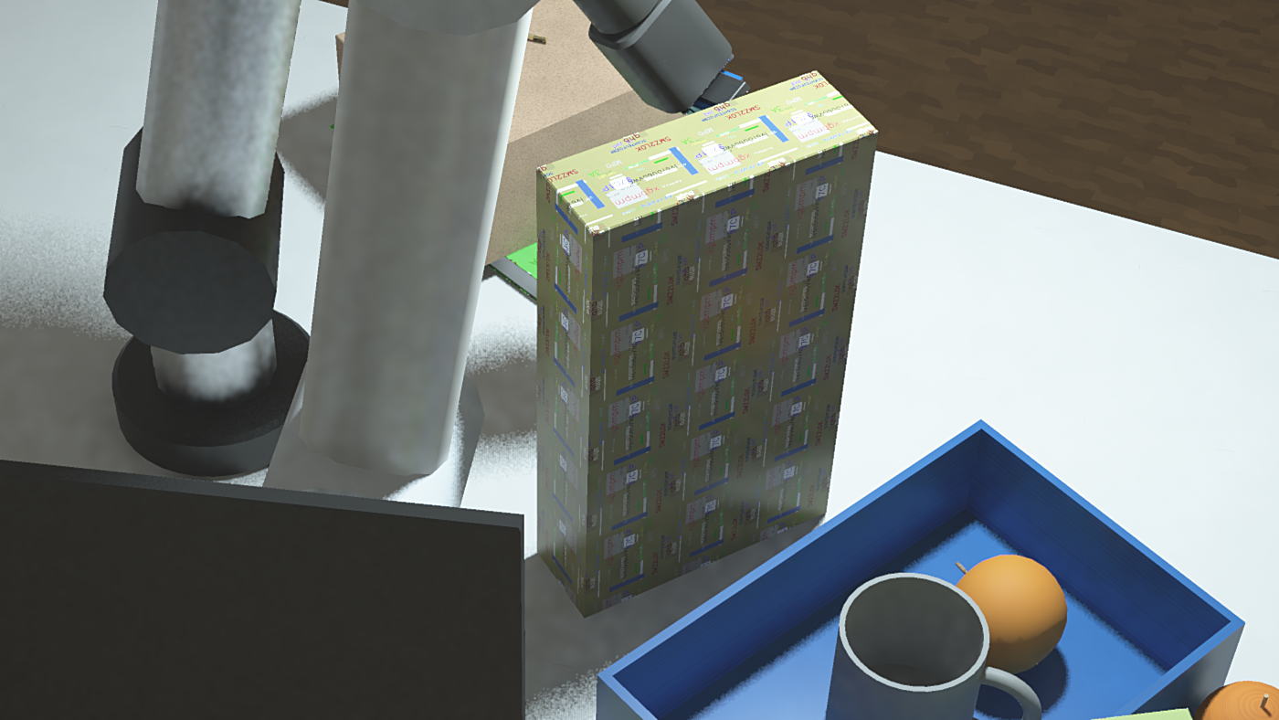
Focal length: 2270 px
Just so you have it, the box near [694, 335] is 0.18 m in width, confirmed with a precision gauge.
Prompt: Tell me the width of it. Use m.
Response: 0.18 m.

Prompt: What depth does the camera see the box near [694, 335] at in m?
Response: 1.19 m.

